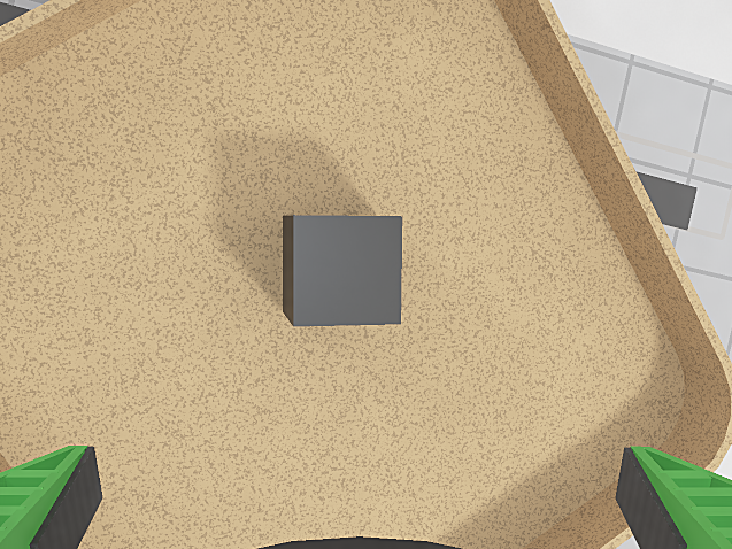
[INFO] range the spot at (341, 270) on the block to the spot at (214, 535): 0.118 metres.
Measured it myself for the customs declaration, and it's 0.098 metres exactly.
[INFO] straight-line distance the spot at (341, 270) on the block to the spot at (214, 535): 0.098 metres.
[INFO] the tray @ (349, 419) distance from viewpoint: 0.228 metres.
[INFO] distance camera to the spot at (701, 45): 0.248 metres.
